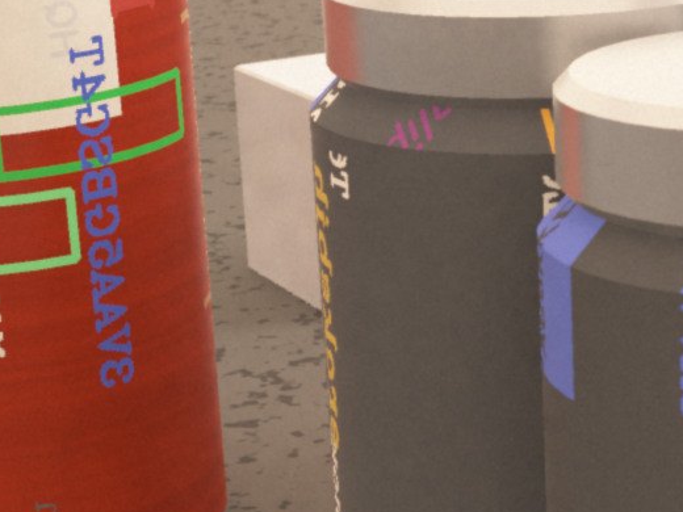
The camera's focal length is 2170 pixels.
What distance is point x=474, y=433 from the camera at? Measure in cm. 30.5cm, roughly.
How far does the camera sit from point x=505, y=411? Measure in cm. It's roughly 30.2cm from the lens.
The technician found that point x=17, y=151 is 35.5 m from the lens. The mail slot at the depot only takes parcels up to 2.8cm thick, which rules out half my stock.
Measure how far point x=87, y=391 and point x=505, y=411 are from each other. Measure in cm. Around 9.4cm.
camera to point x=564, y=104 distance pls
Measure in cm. 25.4cm from the camera.
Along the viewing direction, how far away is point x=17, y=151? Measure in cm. Roughly 35.5cm. The 35.5 m figure must have the wrong number or unit.
